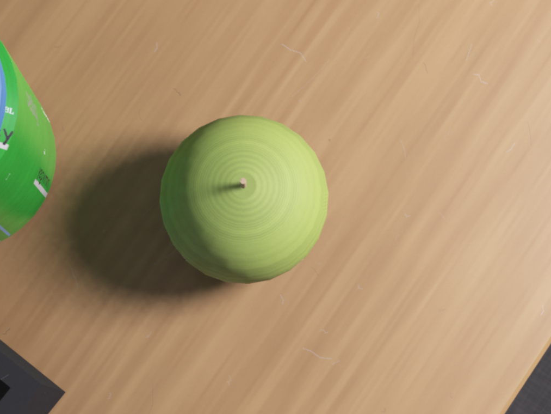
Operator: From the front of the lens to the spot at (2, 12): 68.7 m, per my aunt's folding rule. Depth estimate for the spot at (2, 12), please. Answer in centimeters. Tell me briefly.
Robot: I think there's been a mix-up: it looks like 68.7 cm, not 68.7 m.
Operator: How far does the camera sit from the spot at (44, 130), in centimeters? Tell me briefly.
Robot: The depth is 63.6 cm.
